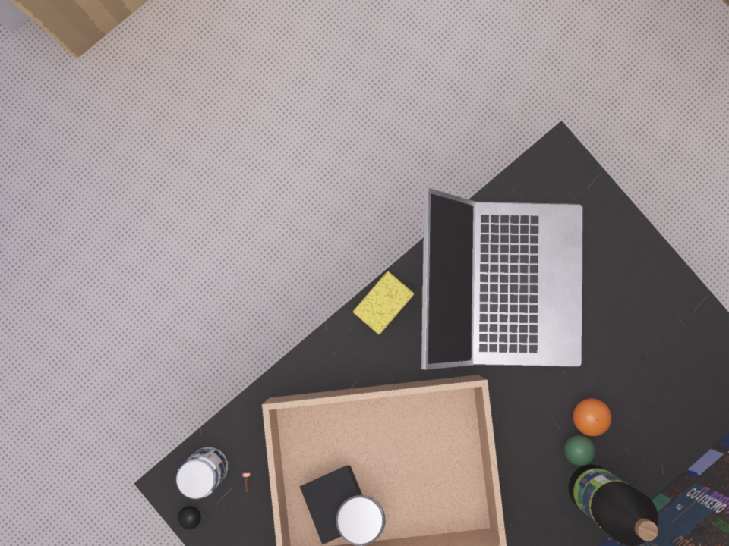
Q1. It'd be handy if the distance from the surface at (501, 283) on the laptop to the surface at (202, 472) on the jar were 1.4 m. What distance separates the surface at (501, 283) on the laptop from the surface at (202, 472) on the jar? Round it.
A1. Close to 0.7 m.

